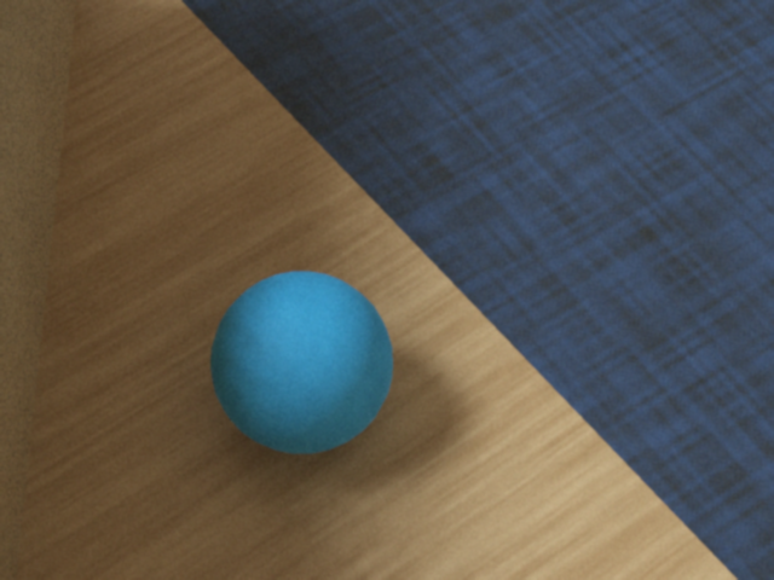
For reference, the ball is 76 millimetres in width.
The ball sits 767 millimetres from the camera.
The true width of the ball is 76 millimetres.
